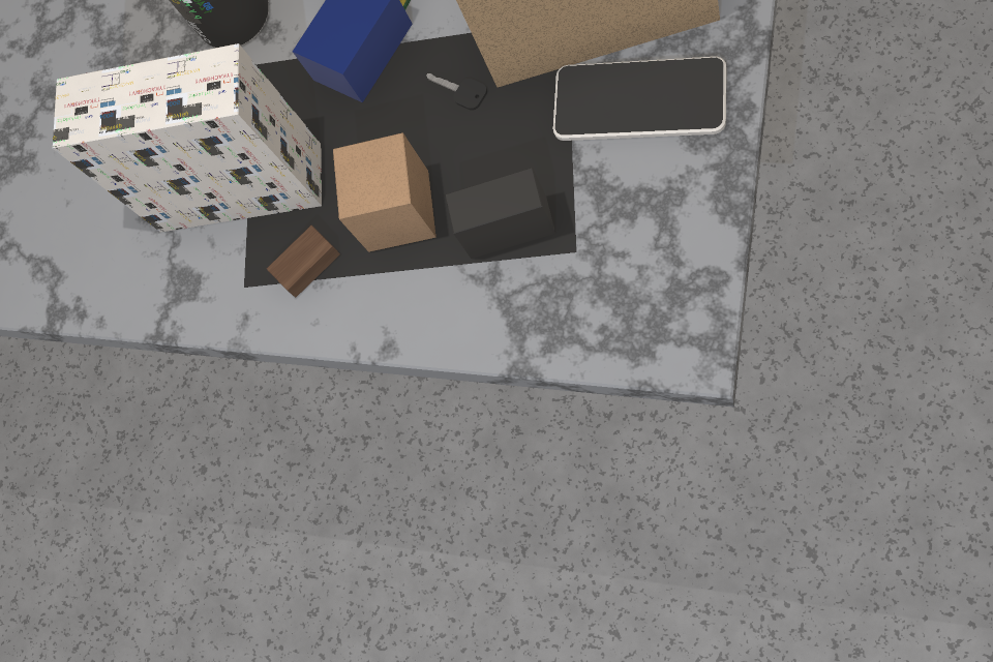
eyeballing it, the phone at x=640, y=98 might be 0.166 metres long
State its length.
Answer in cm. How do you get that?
Distance from the camera ≈ 102.1 cm
Edge pixels: (554, 102), (725, 94)
Size in the image = √((725 - 554)² + (102 - 94)²) = 171 px
Focal length ≈ 1210 px
Real size = distance from the camera · size in the image / focal length = 102.1 · 171 / 1210 = 14.4 cm
